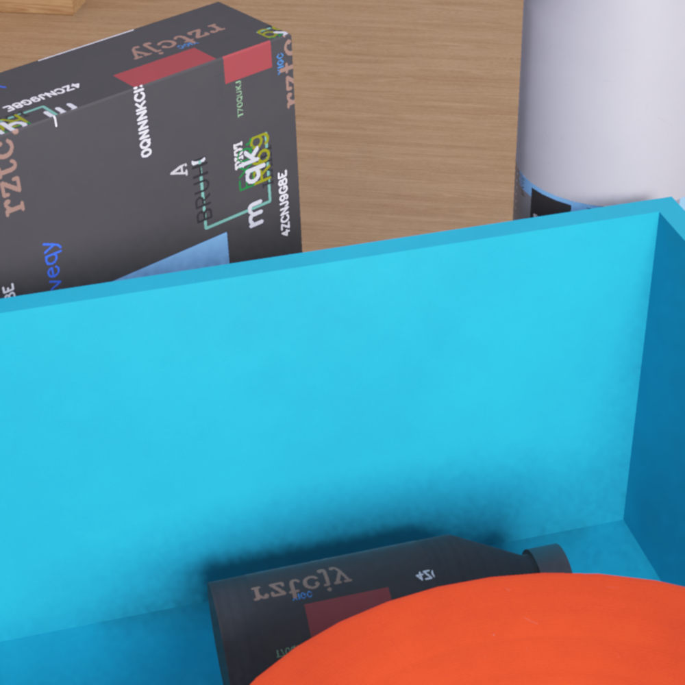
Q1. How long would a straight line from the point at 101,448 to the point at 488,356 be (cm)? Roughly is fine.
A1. 16 centimeters

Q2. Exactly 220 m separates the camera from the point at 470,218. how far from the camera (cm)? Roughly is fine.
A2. 220 m can't be right. It looks like about 224 centimeters.

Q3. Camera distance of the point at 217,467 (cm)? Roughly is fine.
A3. Roughly 59 centimeters.

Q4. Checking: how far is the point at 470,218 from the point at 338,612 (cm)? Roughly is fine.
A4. About 174 centimeters, straight-line.

